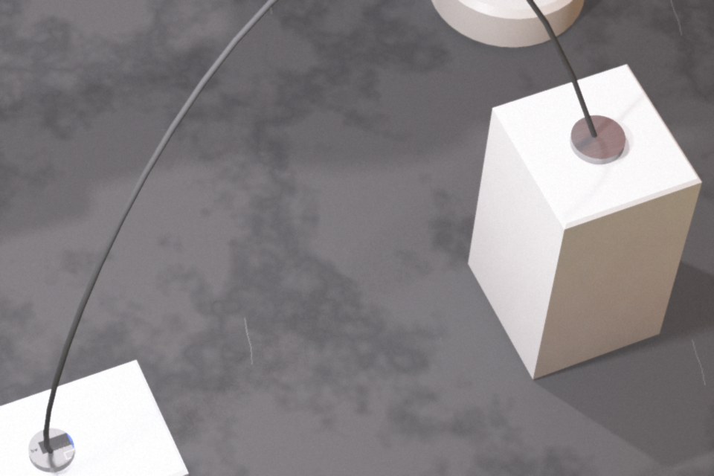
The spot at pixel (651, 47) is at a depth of 1.54 m.
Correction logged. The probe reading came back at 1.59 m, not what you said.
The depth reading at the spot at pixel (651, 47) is 1.59 m.
